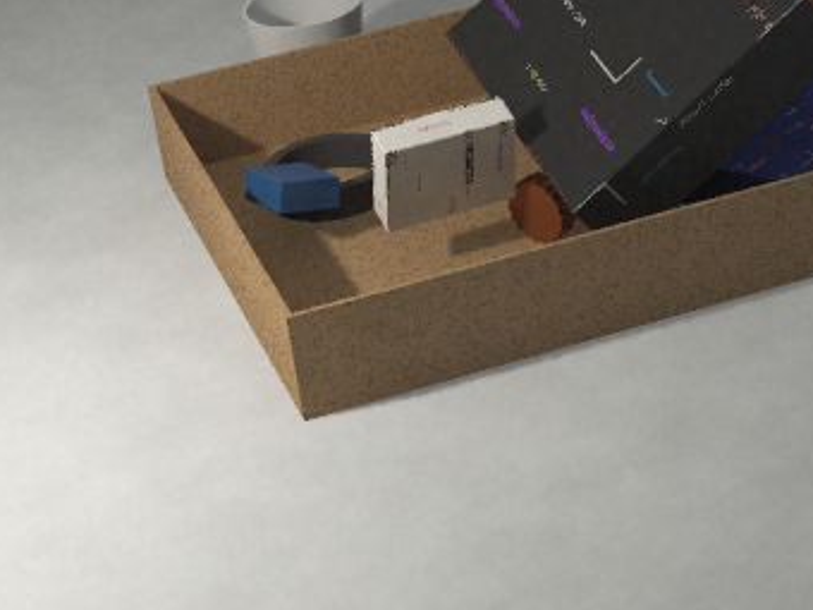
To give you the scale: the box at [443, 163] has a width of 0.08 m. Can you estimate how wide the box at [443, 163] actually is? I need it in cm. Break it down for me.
Actual span ≈ 8.0 cm, as given
There's nothing to calculate: the width is 8.0 cm.
